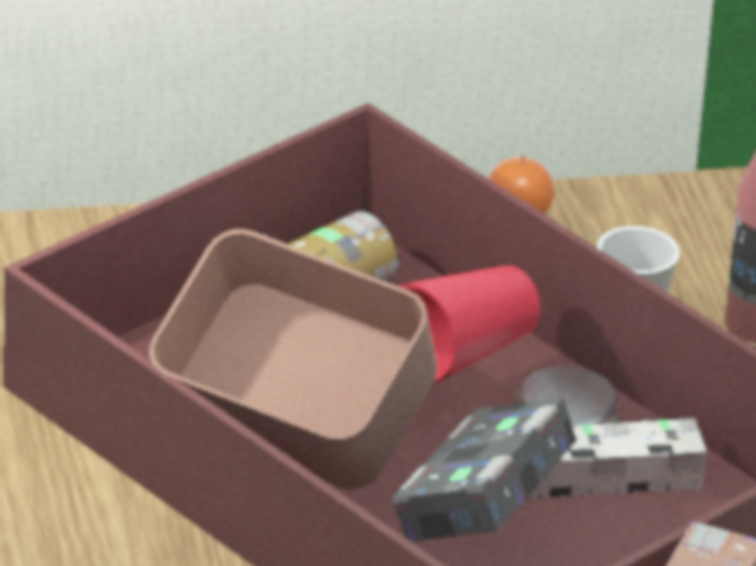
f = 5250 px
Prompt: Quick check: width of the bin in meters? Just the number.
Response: 0.2

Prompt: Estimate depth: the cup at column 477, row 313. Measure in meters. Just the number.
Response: 4.3

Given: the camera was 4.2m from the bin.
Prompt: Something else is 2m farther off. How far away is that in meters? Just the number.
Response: 6.2

